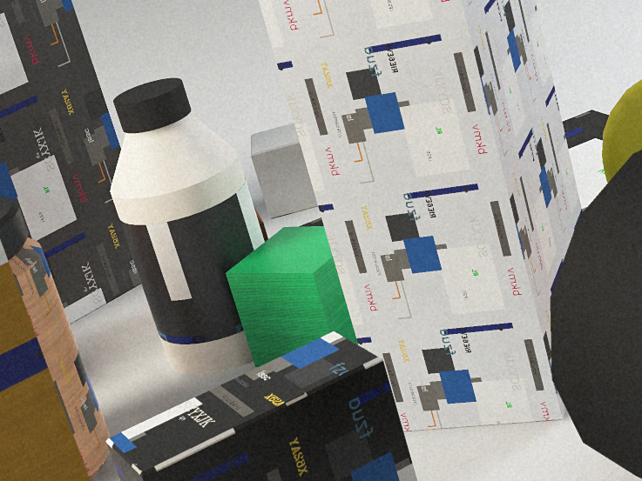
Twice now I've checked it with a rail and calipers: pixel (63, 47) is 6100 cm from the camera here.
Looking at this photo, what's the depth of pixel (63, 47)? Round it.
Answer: That 6100 cm doesn't fit this picture. I'd estimate 72 cm.
